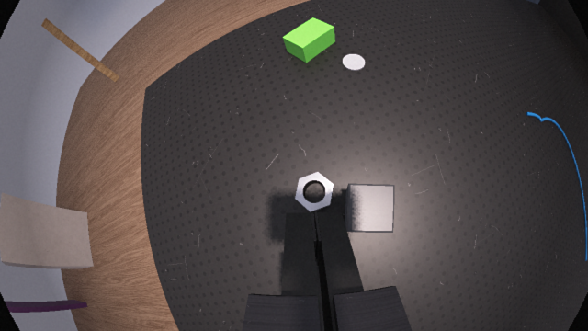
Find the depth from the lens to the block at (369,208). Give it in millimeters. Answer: 115 mm
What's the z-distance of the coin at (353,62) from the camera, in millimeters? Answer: 179 mm
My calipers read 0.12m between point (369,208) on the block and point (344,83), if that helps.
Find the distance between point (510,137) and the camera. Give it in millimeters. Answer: 120 mm
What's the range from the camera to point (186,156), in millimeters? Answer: 190 mm
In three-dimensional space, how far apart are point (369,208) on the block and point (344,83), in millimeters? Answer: 120 mm
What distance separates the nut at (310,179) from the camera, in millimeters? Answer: 143 mm
